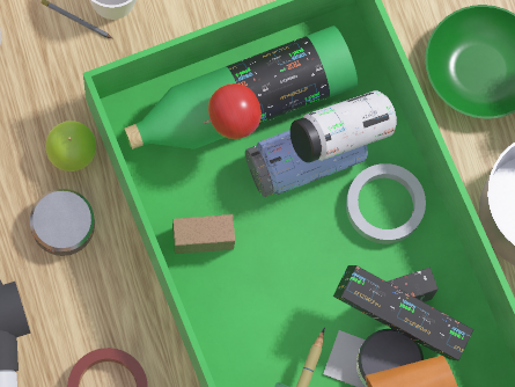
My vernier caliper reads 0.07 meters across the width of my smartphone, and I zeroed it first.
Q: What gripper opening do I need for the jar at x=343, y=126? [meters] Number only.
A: 0.06
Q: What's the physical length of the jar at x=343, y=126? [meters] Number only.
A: 0.14
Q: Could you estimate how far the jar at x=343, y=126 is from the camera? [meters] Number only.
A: 2.69
